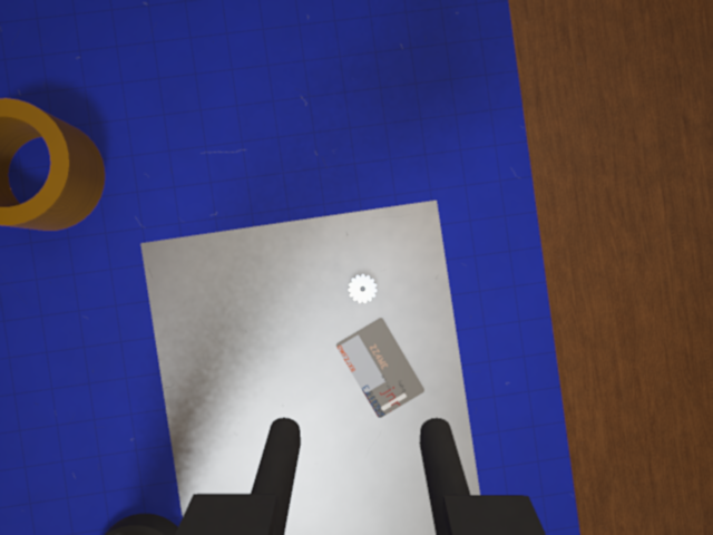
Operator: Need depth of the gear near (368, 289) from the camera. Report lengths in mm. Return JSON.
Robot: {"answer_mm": 364}
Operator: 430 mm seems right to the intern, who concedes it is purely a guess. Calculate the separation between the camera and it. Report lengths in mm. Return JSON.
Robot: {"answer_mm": 364}
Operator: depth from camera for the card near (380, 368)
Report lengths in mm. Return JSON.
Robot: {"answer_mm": 373}
